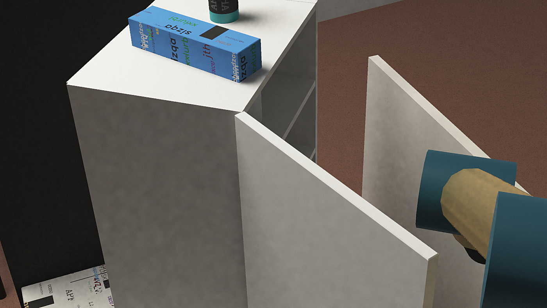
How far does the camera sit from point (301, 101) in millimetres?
1162mm
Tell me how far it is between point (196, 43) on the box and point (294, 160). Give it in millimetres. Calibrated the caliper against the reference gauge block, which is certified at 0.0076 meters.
238mm
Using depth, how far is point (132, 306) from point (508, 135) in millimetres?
2010mm
